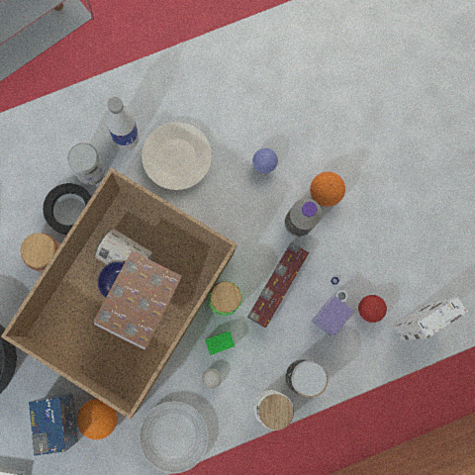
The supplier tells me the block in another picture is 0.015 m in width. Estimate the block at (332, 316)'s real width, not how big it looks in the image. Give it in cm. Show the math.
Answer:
Distance from the camera ≈ 152.7 cm
Edge pixels: (321, 307), (342, 324)
Span in pixels = √((342 − 321)² + (324 − 307)²) = 27 px
Focal length ≈ 730 px
Physical span = distance from the camera × span in pixels / focal length = 152.7 × 27 / 730 = 5.6 cm
